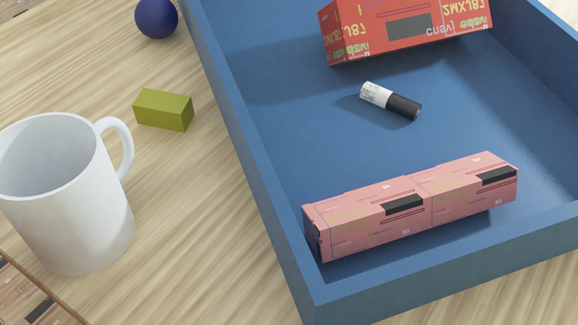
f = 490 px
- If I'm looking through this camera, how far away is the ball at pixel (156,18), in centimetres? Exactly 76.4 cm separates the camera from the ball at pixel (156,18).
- Using the given value, 76.4 cm.
